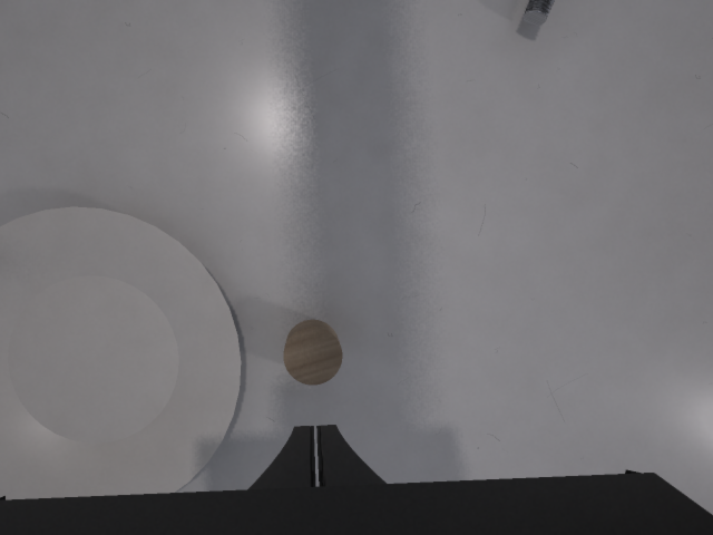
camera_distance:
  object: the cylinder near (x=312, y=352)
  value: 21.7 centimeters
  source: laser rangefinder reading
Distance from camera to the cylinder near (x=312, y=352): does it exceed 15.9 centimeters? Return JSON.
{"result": true}
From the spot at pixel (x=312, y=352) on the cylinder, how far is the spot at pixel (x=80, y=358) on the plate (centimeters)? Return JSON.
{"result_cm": 12.9}
